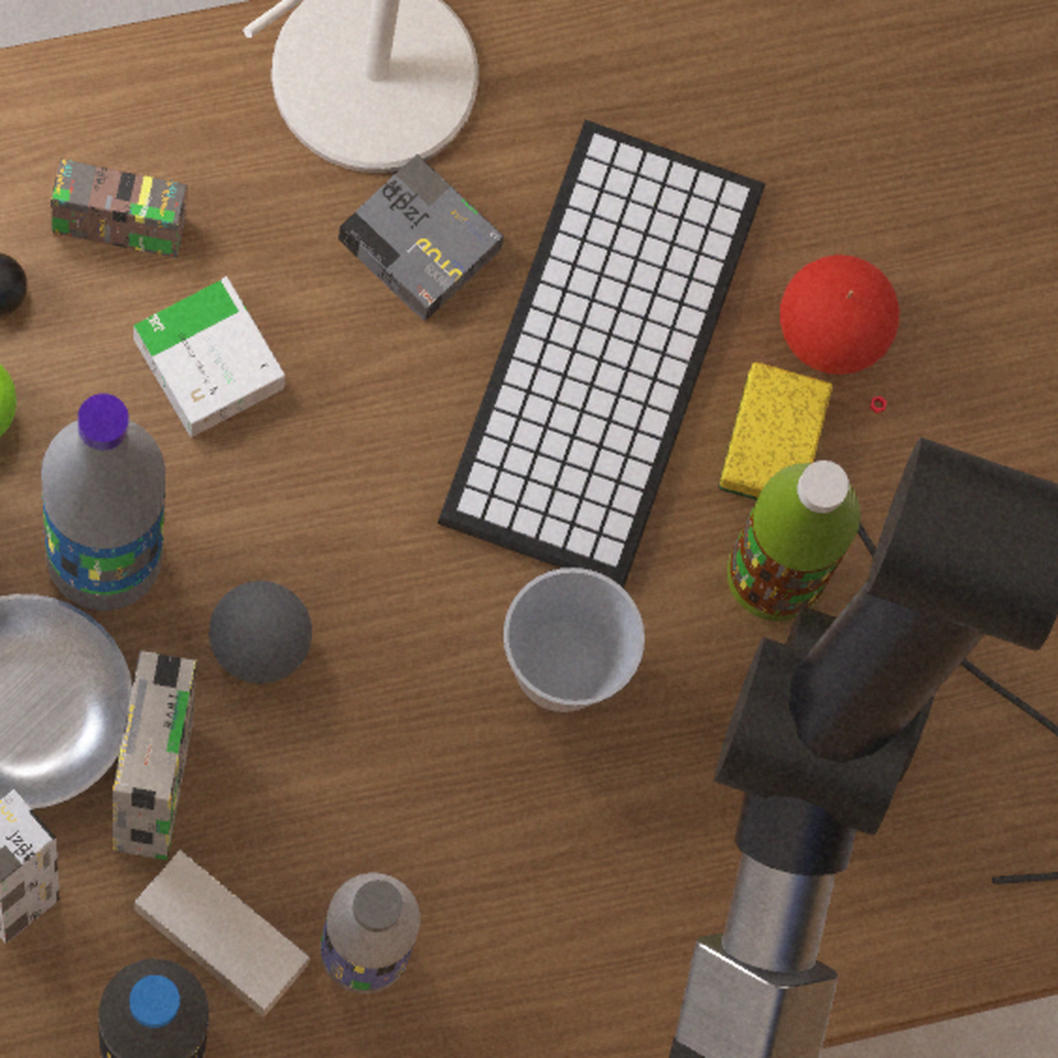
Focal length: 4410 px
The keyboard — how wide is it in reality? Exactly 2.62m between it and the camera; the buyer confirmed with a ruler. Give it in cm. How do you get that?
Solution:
Distance = 262.0 cm, as given
Edge pixels: (512, 322), (693, 386)
Span in the image = √((693 − 512)² + (386 − 322)²) = 192 px
Physical span = distance × span in the image ÷ focal length = 262.0 × 192 ÷ 4410 = 11.4 cm
